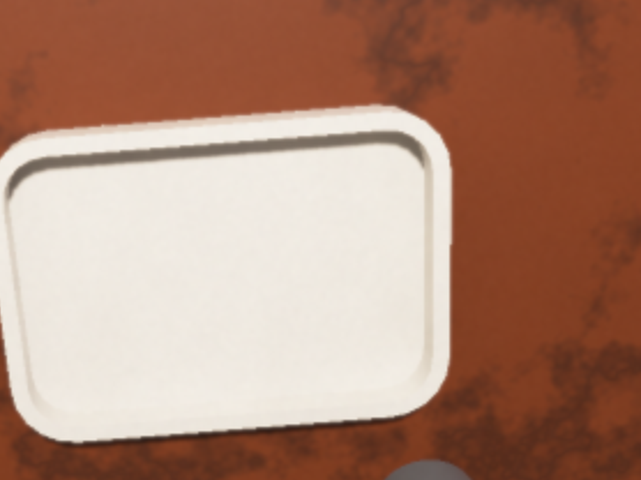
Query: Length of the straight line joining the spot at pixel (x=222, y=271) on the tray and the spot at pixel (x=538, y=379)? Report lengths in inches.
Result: The distance is about 3 in.
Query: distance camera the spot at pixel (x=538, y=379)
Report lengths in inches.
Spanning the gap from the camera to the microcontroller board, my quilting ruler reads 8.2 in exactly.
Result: 9 in.
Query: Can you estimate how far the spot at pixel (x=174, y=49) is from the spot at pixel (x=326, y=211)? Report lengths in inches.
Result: Approximately 2 in.
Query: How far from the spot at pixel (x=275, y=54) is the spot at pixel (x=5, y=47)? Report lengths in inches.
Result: My estimate is 2 in.
